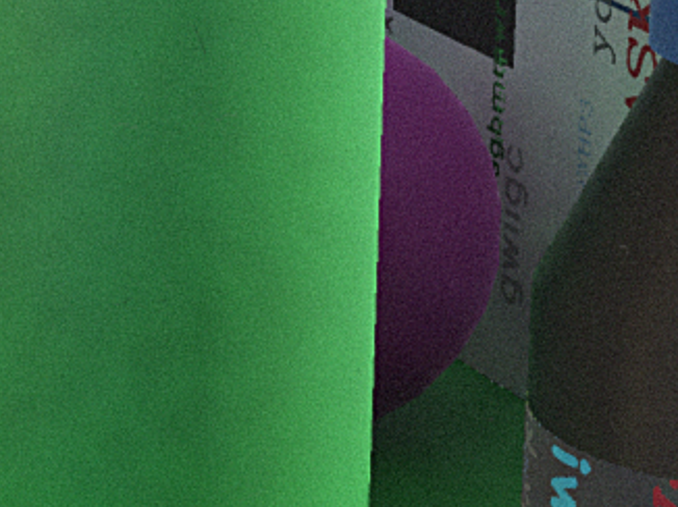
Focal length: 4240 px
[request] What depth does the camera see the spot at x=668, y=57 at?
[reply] I'd estimate 44 centimeters.
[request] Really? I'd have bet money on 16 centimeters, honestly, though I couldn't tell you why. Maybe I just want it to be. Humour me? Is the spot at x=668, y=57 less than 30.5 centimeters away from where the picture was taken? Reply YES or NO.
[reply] NO
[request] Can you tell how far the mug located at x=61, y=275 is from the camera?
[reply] Close to 53.1 centimeters.
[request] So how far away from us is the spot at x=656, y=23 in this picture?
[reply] Around 44.2 centimeters.
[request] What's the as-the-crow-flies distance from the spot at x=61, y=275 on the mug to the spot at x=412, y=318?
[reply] I get 12 centimeters.
